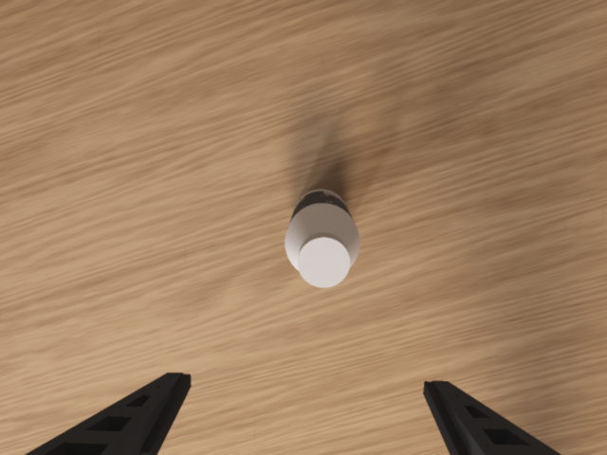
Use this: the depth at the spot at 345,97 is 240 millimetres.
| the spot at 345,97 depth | 240 millimetres |
